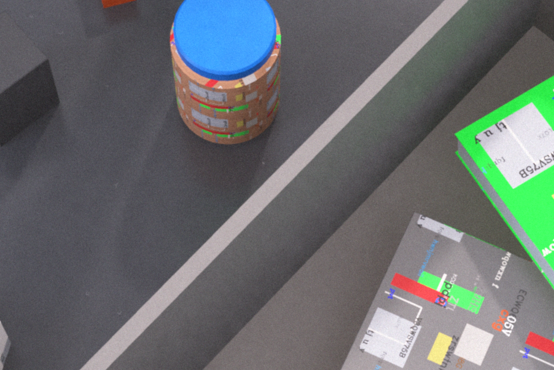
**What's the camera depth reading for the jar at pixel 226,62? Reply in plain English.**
The depth is 4.3 ft.

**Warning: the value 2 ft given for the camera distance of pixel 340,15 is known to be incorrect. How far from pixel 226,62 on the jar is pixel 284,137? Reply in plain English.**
It comes to 0.5 ft.

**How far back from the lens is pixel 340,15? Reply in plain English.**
Its depth is about 4.8 ft.

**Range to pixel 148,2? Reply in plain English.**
4.8 ft or so.

